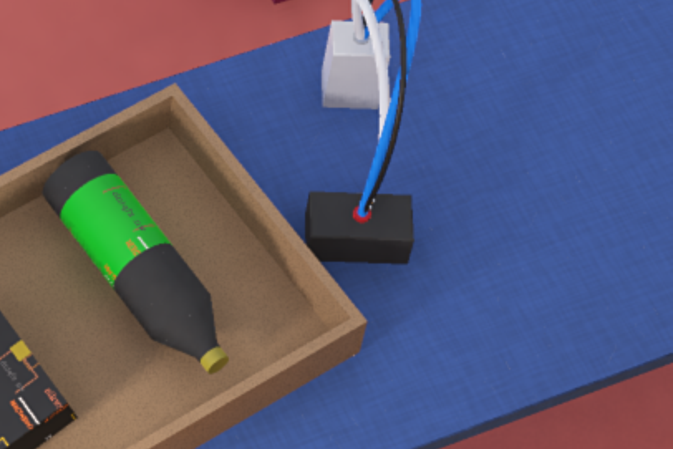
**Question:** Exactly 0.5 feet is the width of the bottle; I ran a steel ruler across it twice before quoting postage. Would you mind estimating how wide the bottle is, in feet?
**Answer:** 0.5

